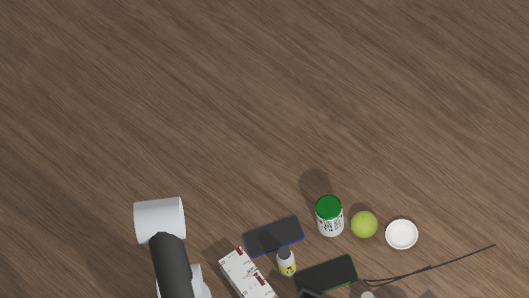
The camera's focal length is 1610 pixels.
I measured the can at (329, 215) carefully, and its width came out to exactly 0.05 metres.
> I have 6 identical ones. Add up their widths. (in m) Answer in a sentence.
That would be 0.3 metres.
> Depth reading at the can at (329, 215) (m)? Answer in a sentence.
In camera coordinates, the can at (329, 215) has a depth of 3.13 metres.
